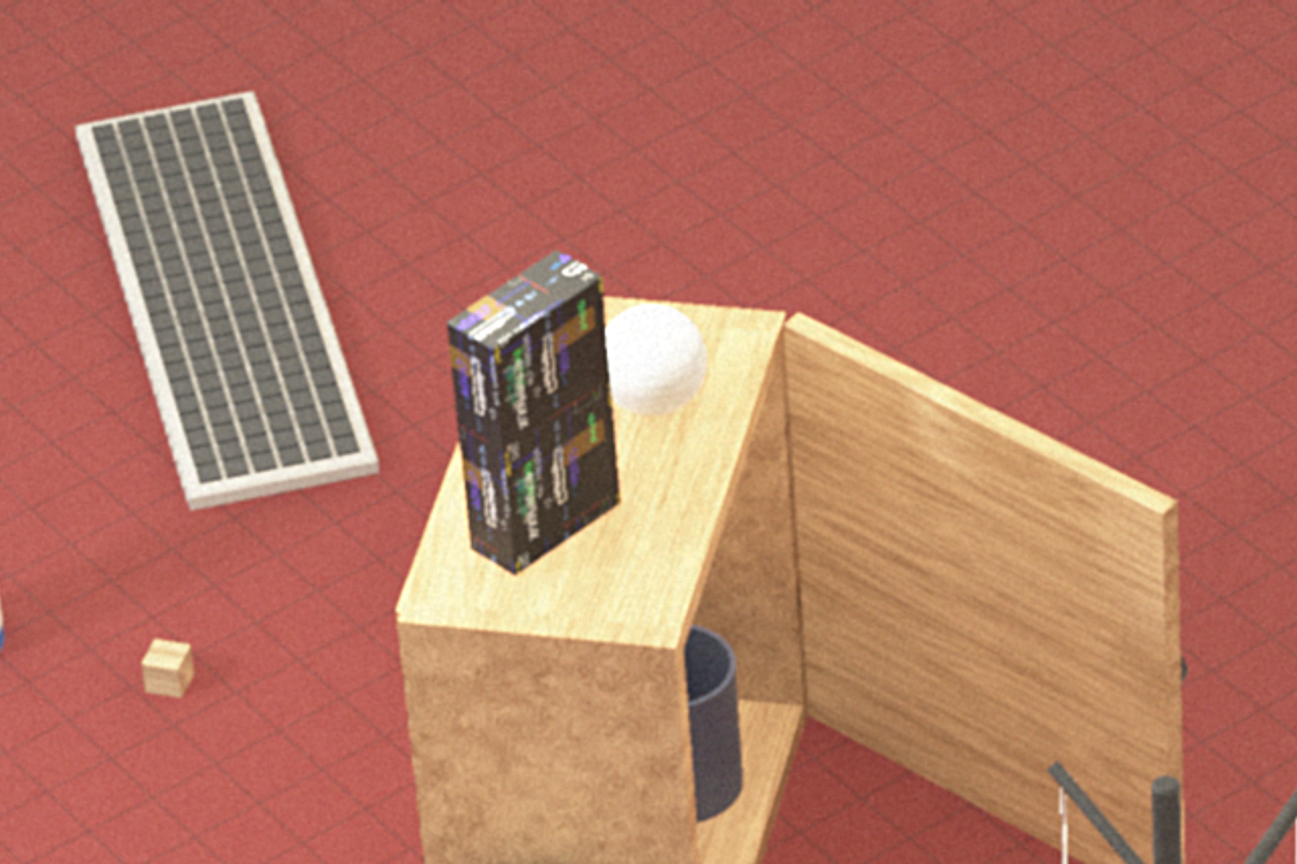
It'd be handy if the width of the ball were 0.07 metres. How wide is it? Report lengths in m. 0.06 meters
